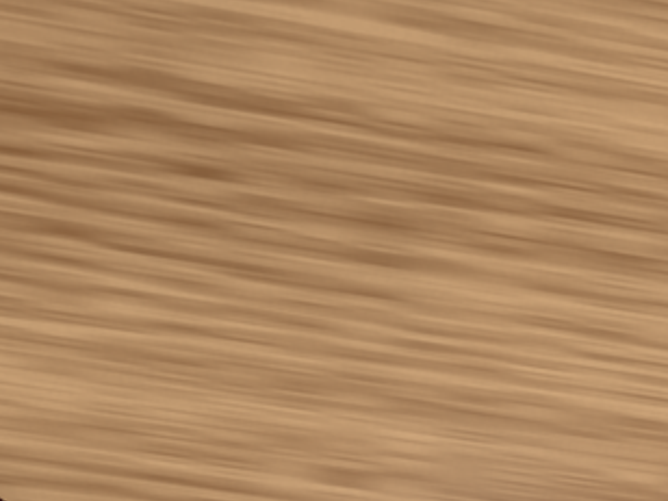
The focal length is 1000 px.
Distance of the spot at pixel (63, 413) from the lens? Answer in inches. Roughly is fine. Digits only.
5

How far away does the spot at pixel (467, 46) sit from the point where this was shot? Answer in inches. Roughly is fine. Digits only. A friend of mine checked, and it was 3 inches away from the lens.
3

